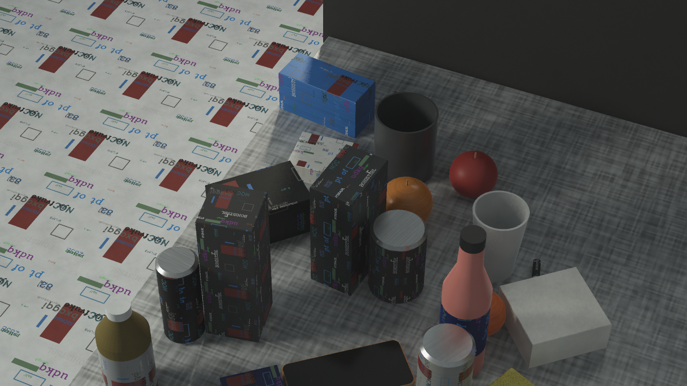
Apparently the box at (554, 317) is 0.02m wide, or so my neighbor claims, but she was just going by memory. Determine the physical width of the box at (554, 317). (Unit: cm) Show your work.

Distance from the camera ~ 169.1 cm
Edges: (507, 329), (598, 304)
Apparent size = sqrt((598 - 507)**2 + (329 - 304)**2) = 94 px
Focal length ~ 1330 px
Actual size = distance from the camera * apparent size / focal length = 169.1 * 94 / 1330 = 12.0 cm
